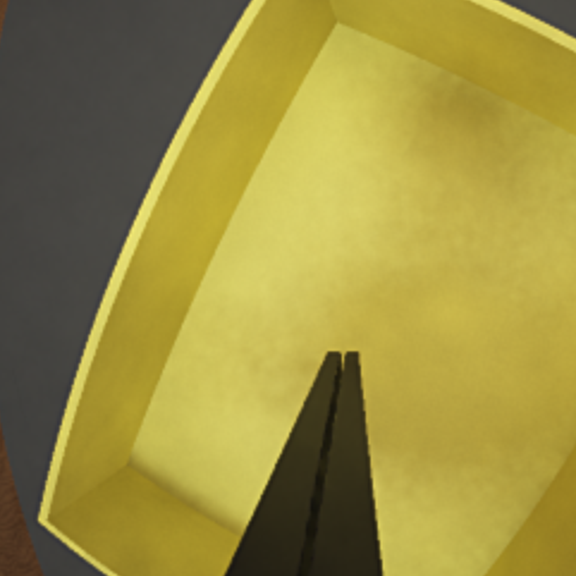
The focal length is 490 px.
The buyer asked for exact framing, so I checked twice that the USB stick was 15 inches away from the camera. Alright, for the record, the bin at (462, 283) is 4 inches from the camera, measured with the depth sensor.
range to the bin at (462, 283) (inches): 4
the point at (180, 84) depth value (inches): 4.6
